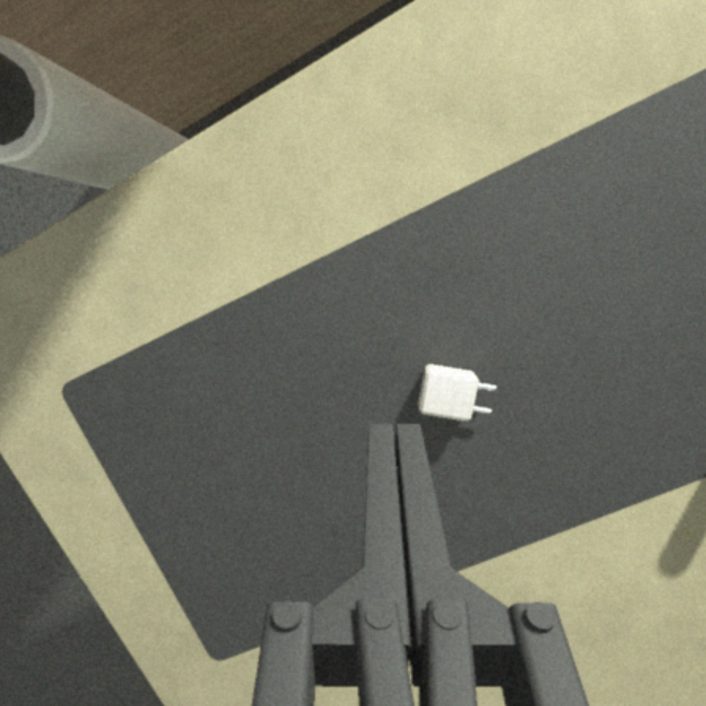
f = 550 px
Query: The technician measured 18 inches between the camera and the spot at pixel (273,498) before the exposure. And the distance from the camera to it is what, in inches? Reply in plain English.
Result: 18 inches from the camera.
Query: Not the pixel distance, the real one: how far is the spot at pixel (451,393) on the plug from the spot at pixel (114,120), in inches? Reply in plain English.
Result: It comes to 15 inches.
